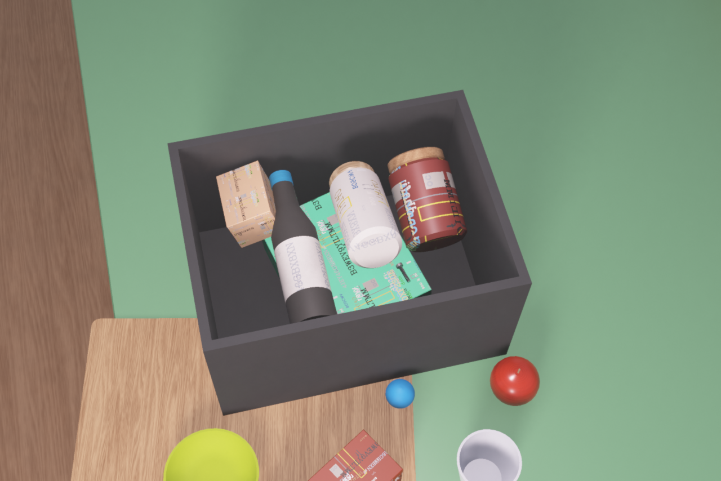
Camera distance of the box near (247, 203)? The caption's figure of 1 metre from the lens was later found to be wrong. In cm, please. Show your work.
True size ≈ 6.7 cm
Endpoints: (223, 211), (273, 197)
Size in pixels = sqrt((273 - 223)^2 + (211 - 197)^2) = 52 px
Focal length ≈ 1000 px
Depth = focal length * true size / size in pixels = 1000 * 6.7 / 52 = 128.8 cm
